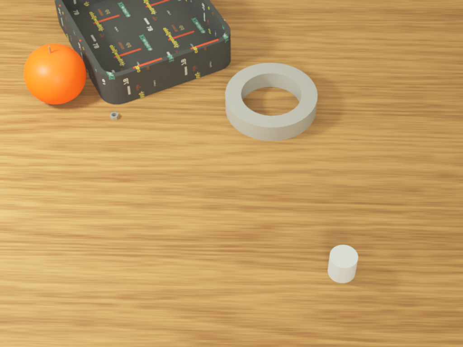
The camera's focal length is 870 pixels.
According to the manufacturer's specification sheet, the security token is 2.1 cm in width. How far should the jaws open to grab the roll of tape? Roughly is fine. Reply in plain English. Close to 11 cm.
